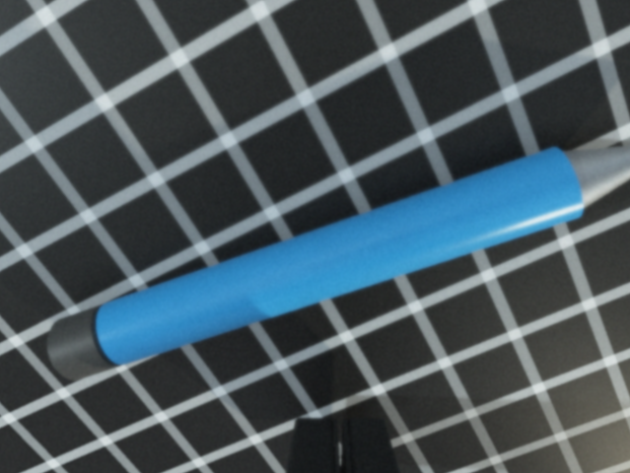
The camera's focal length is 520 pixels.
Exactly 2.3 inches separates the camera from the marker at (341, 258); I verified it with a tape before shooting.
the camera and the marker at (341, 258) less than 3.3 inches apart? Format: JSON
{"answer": true}
